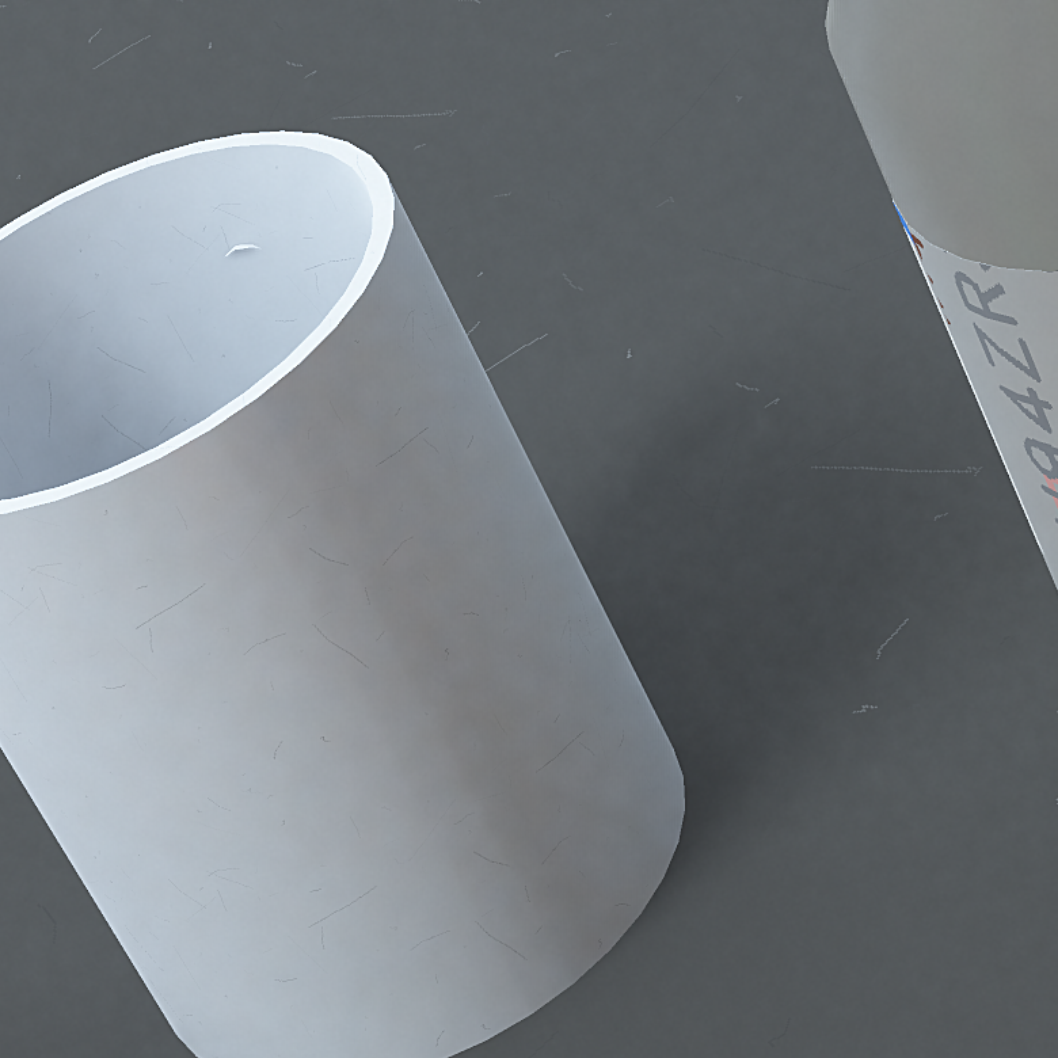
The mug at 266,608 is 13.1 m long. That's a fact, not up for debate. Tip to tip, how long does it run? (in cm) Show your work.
13.1 m can't be right, so I'll go by the picture.
Distance from the camera ≈ 58.6 cm
Opposite edges: (49, 201), (471, 1046)
Size in the image = sqrt((471 - 49)^2 + (1046 - 201)^2) = 945 px
Focal length ≈ 4260 px
Real size = distance from the camera * size in the image / focal length = 58.6 * 945 / 4260 = 13.0 cm
